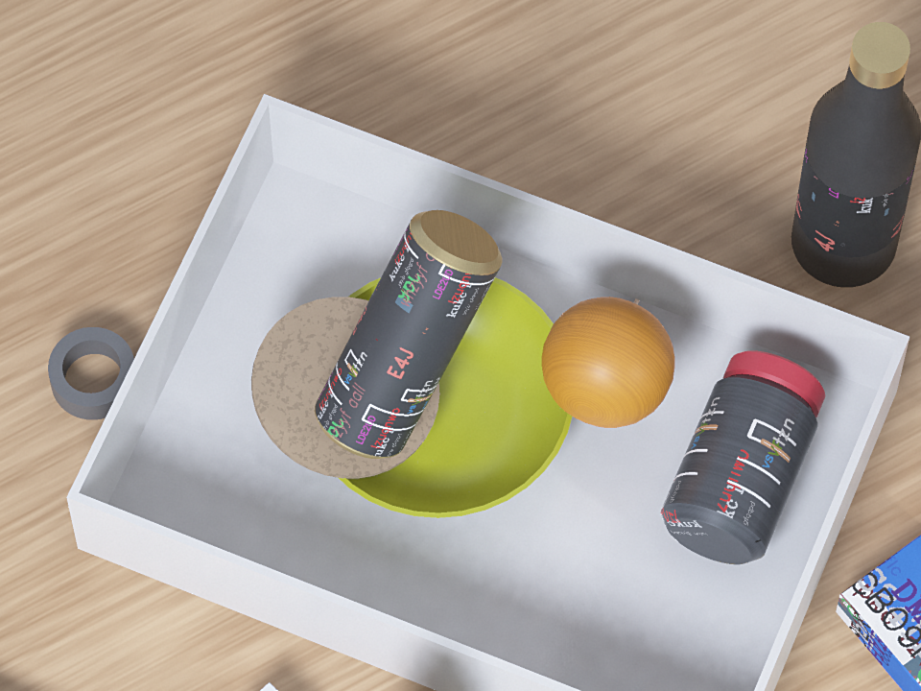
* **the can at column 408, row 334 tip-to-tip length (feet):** 0.5
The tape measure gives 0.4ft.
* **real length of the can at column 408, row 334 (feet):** 0.4
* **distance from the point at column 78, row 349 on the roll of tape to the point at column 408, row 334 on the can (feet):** 0.6
